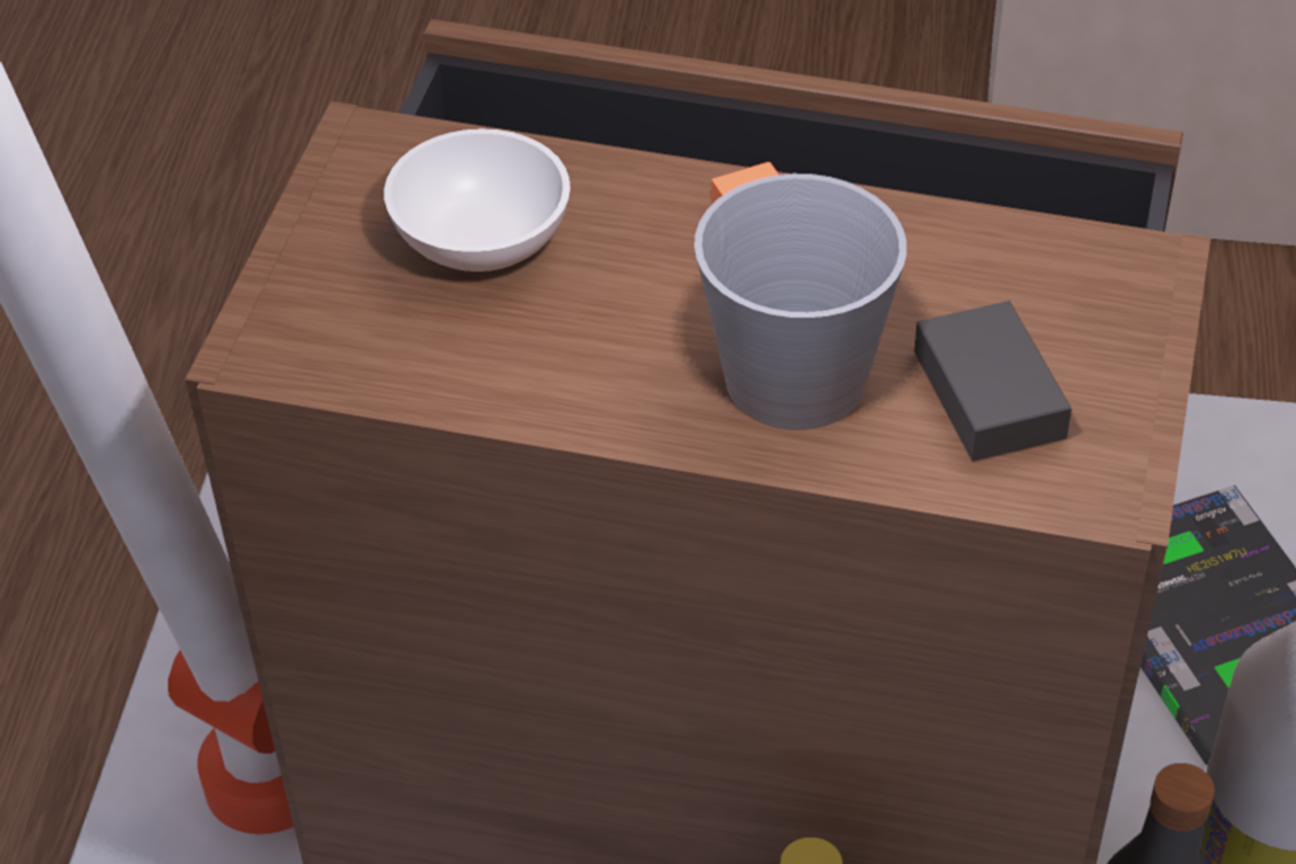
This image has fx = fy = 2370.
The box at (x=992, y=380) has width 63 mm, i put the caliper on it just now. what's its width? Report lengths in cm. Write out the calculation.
Physical size ≈ 6.3 cm (given)
So the width is 6.3 cm.
